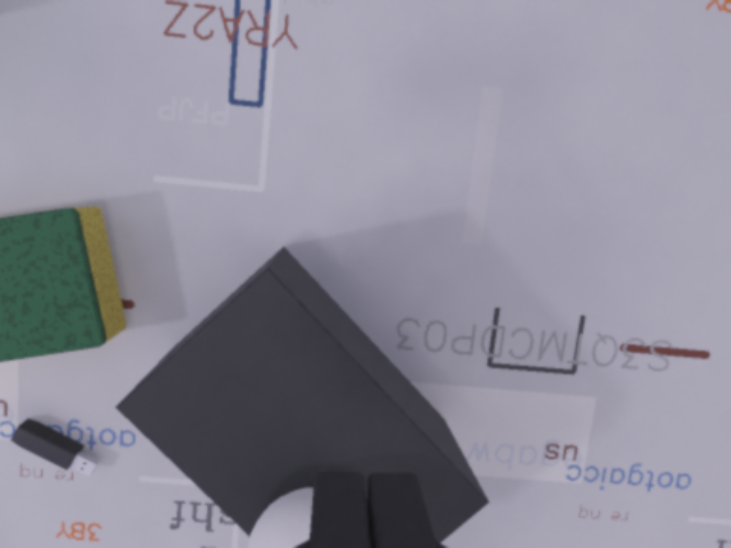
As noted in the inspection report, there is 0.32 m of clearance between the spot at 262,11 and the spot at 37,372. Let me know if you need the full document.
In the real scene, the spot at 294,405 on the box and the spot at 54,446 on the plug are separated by 0.23 m, point to point.
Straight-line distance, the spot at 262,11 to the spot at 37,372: 0.32 m.
